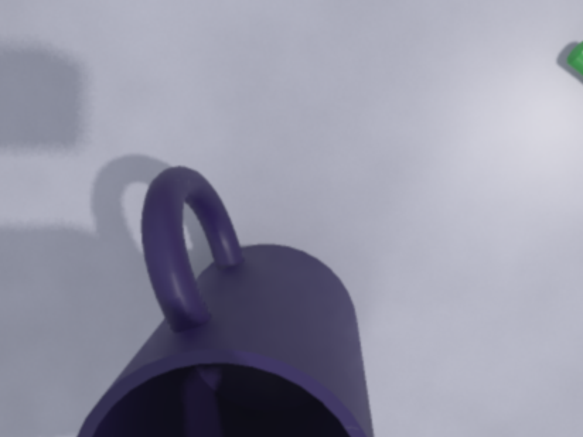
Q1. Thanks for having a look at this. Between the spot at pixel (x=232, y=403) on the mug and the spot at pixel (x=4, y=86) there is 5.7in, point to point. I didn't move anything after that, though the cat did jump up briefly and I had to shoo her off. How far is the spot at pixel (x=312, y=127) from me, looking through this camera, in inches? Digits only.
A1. 8.8

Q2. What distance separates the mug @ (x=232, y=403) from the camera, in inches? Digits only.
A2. 9.3

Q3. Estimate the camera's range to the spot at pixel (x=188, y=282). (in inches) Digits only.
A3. 5.6

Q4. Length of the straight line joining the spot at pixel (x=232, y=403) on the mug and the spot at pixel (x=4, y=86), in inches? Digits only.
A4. 5.7

